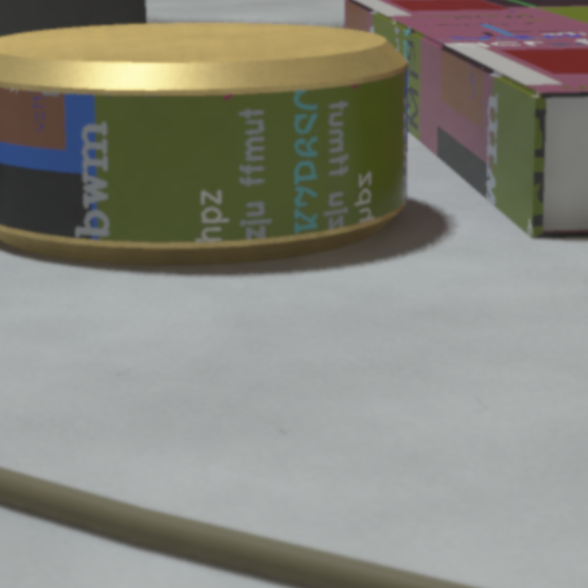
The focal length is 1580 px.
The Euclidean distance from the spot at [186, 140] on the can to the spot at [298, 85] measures 21 millimeters.
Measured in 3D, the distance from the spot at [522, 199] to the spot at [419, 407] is 106 millimeters.
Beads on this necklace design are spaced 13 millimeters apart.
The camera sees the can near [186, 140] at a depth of 263 millimeters.
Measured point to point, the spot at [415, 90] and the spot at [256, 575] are 264 millimeters apart.
